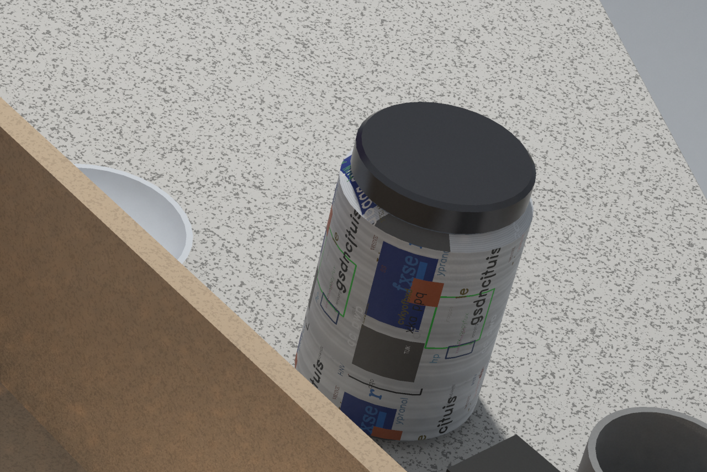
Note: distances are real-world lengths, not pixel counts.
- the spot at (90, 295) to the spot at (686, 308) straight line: 34cm
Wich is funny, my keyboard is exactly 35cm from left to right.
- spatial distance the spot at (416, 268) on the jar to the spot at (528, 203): 6cm
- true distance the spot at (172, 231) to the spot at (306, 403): 26cm
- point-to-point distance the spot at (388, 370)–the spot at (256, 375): 15cm
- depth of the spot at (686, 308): 112cm
